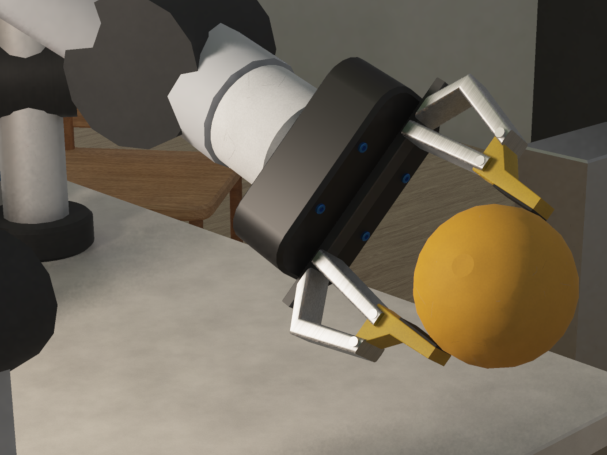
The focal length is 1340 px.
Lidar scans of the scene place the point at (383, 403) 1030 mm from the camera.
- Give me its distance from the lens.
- 1030 mm from the camera.
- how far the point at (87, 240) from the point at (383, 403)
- It comes to 462 mm.
